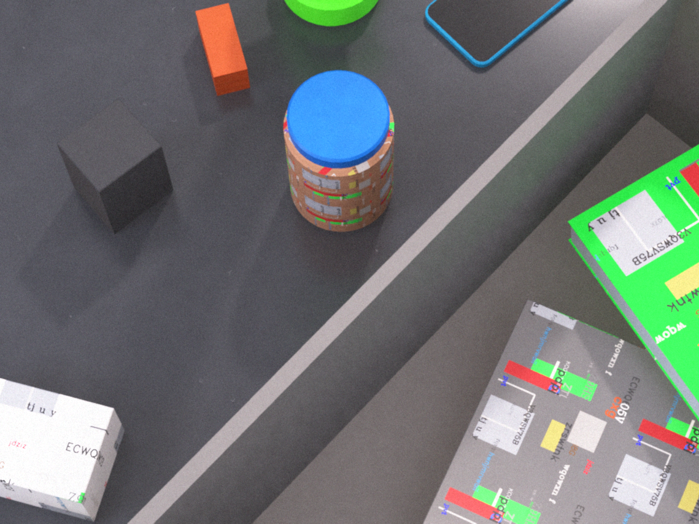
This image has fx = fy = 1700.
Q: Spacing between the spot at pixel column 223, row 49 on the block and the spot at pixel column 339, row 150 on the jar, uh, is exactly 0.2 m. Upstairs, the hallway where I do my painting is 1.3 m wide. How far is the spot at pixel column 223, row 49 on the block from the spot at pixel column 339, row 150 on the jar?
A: 0.2 m
